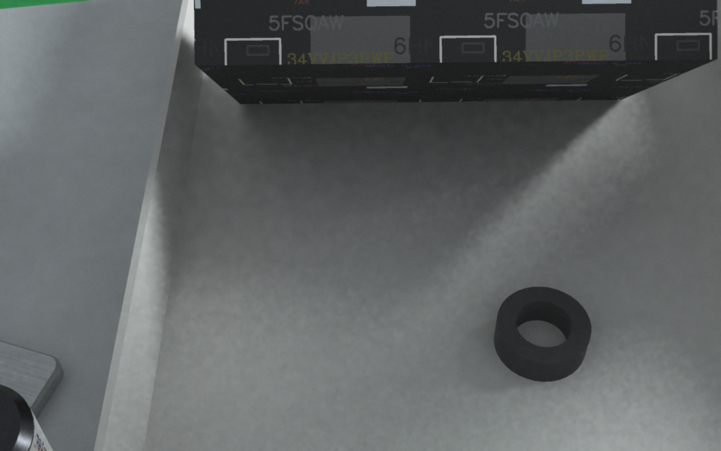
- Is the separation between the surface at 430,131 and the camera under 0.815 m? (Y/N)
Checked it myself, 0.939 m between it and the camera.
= N.
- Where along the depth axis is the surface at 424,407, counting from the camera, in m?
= 0.733
